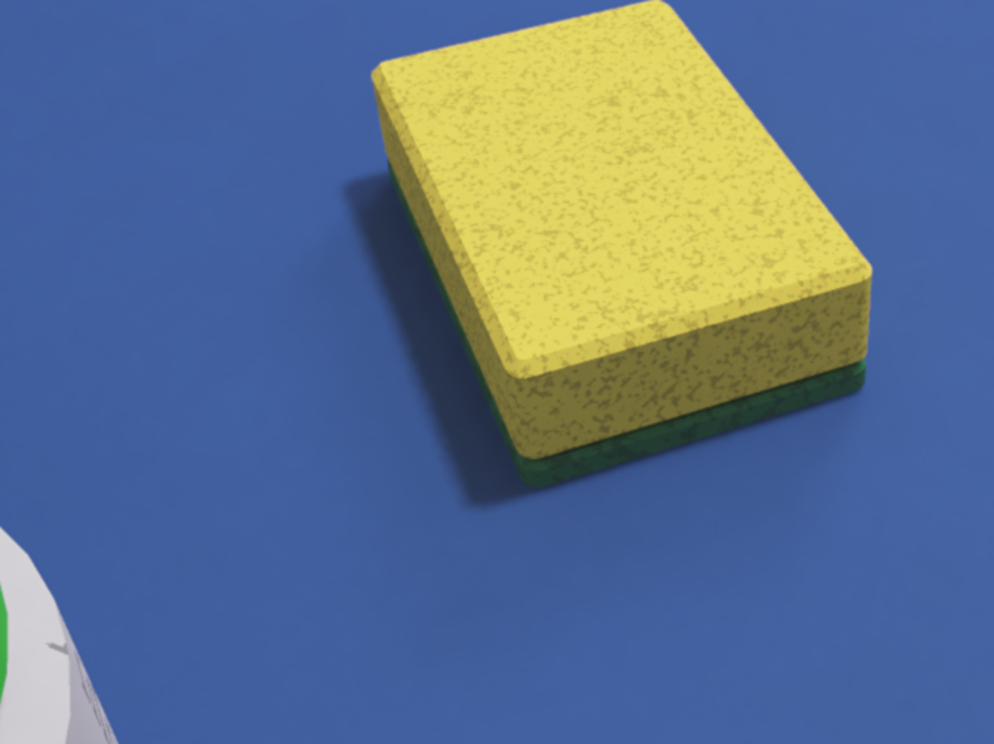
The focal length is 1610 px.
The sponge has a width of 6.9 centimetres.
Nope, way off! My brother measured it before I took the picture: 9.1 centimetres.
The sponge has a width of 9.1 centimetres.
